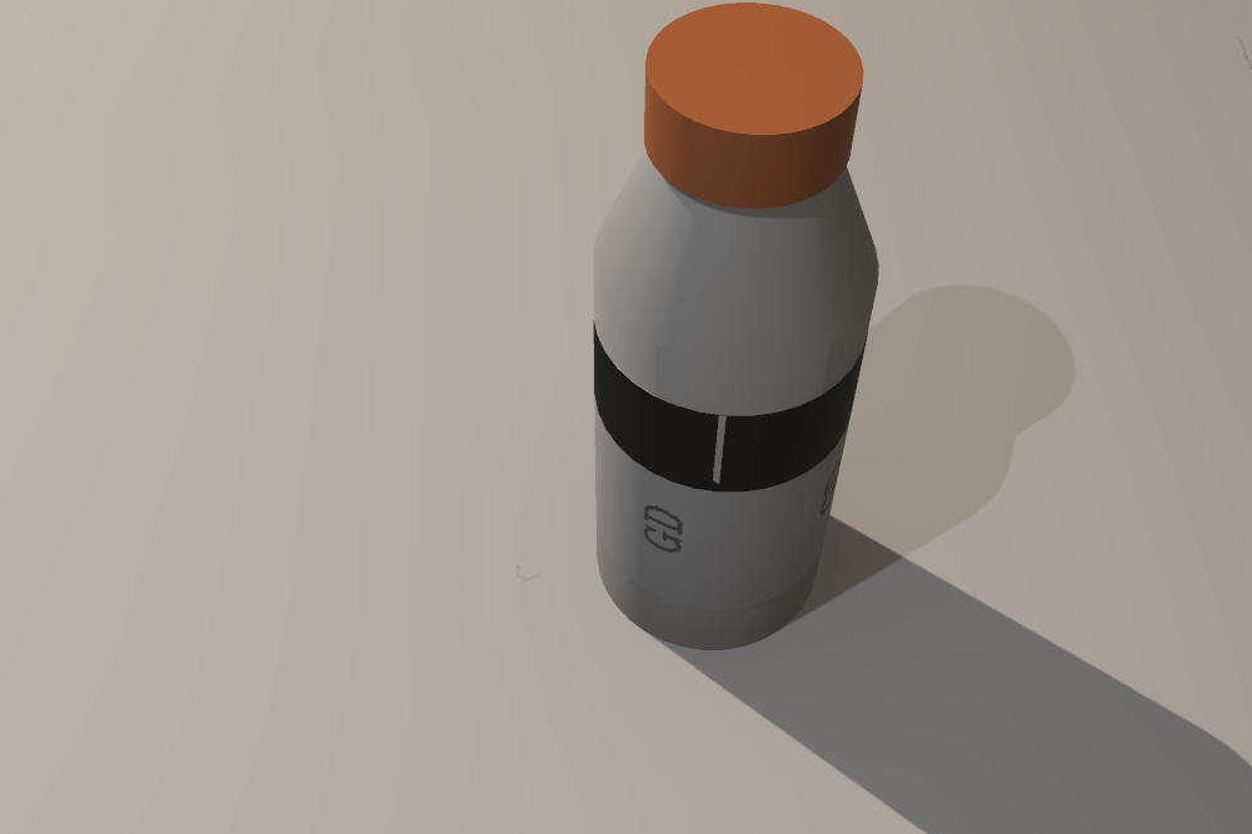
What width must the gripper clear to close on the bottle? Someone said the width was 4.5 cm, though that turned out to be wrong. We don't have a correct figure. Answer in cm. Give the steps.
Distance ~ 20.8 cm
Endpoints: (594, 326), (868, 326)
Span in pixels = 868 - 594 = 274 px
Focal length ~ 1340 px
Physical span = distance * span in pixels / focal length = 20.8 * 274 / 1340 = 4.3 cm
